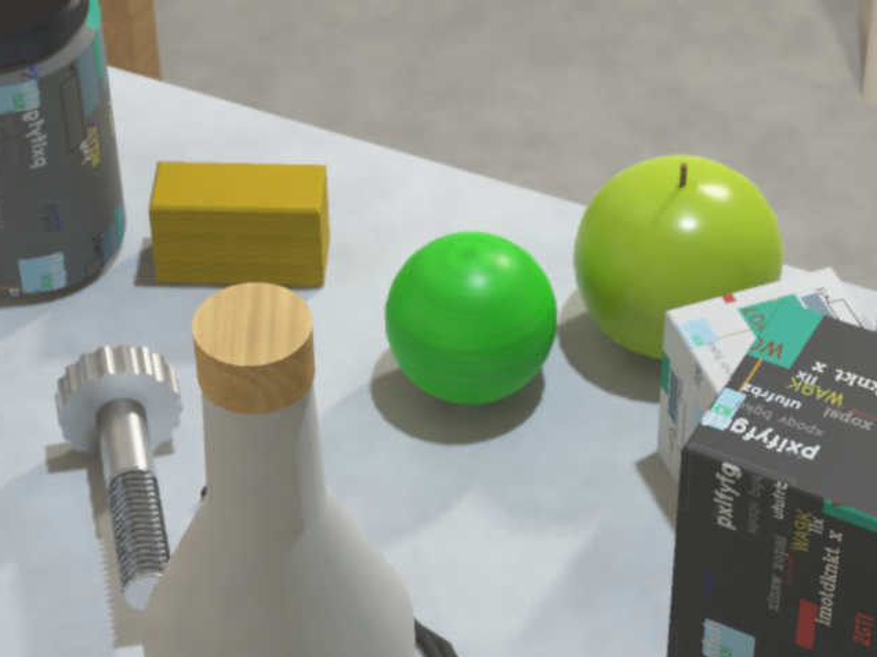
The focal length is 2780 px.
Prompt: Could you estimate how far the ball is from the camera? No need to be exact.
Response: The ball sits about 104cm away.

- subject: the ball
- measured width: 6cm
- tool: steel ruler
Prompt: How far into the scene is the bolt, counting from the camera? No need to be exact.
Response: 96cm from the camera.

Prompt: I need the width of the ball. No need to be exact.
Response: 6cm wide.

